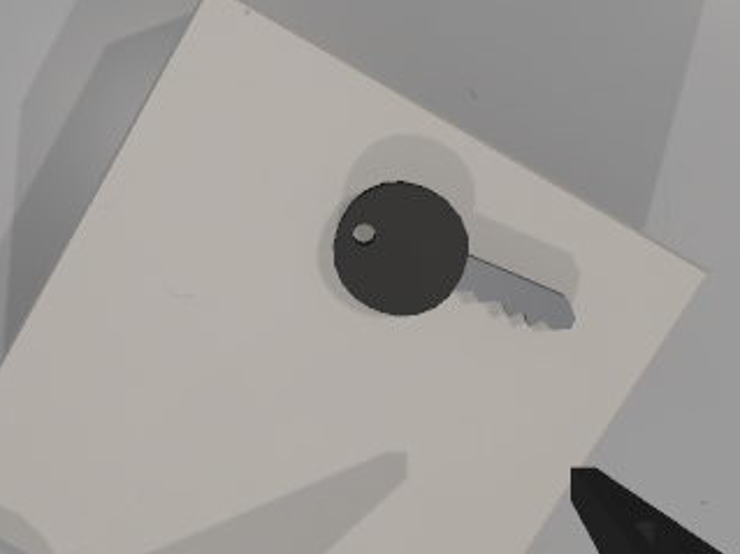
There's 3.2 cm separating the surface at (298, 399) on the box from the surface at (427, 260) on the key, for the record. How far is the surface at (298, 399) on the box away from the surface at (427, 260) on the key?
3.2 cm
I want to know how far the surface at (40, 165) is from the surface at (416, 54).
7.7 cm
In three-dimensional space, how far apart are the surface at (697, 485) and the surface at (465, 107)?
9 cm
